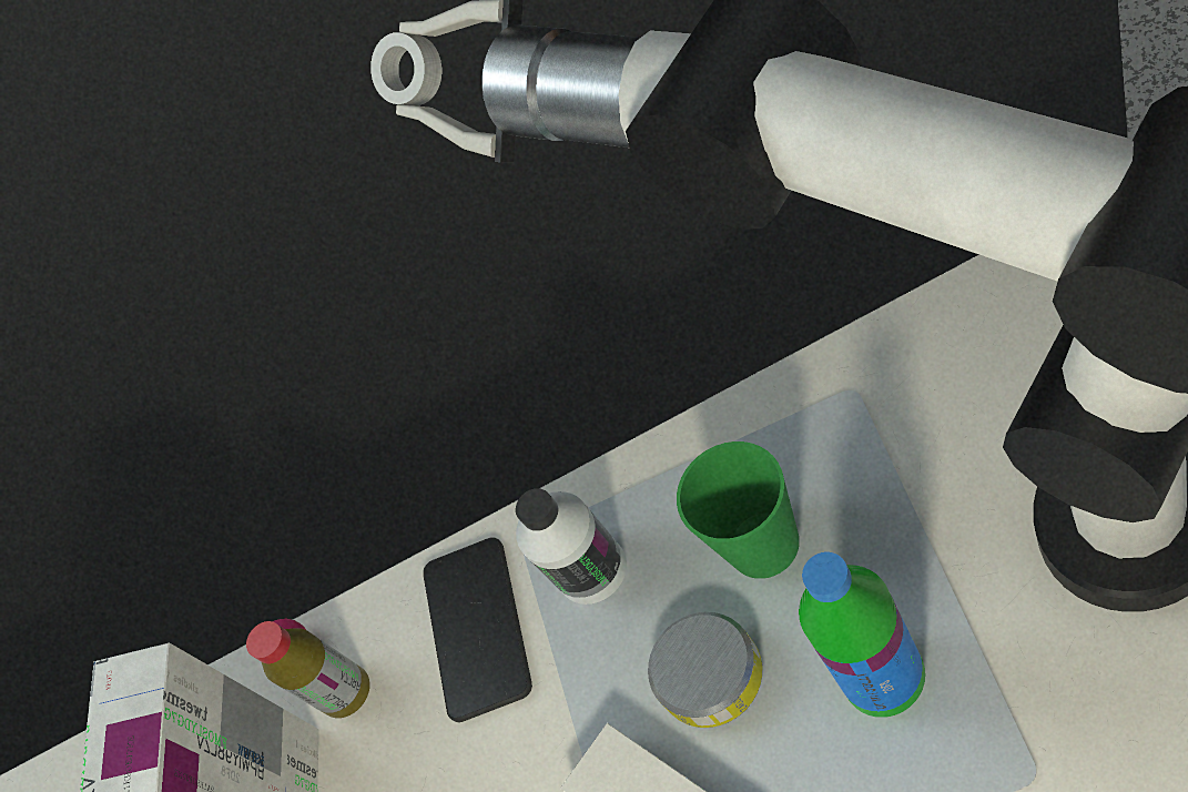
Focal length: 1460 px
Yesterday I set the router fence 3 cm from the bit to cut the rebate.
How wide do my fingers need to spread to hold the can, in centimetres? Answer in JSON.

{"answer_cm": 8.9}

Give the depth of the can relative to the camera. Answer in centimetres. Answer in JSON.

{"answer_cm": 111.7}

